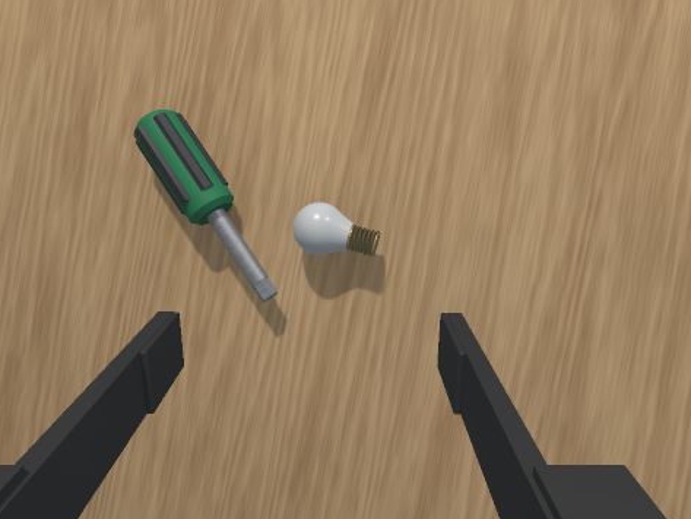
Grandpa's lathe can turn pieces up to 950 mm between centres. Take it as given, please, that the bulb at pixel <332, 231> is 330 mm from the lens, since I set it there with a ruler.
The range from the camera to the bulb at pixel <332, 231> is 330 mm.
